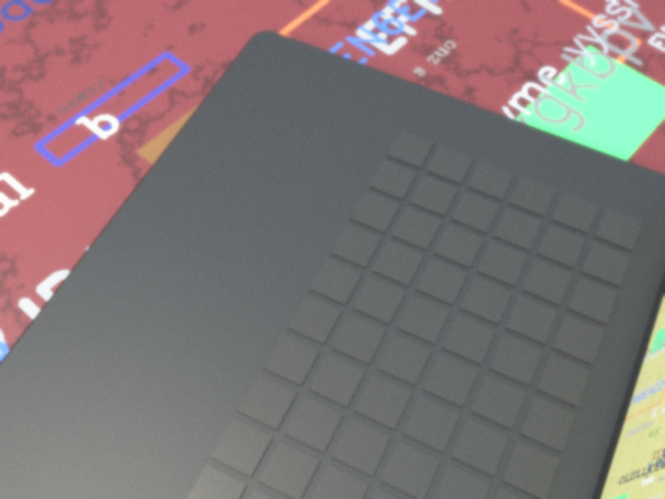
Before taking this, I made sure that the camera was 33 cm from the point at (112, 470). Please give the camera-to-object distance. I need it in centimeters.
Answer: 33
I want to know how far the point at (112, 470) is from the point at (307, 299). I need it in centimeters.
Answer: 11
